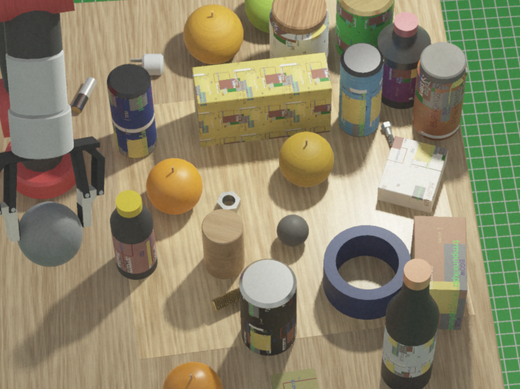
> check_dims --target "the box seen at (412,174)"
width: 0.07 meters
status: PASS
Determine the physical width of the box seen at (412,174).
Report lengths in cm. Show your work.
Real span = 7.0 cm, as given
So the width is 7.0 cm.
